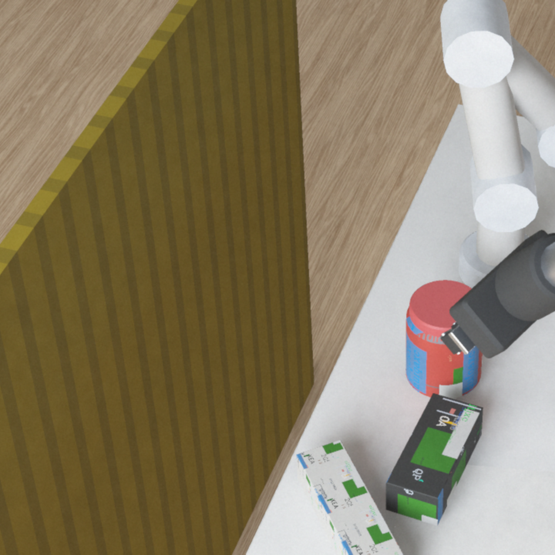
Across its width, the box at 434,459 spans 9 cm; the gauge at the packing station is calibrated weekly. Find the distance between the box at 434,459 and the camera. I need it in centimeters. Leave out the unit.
235
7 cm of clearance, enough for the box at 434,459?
nope
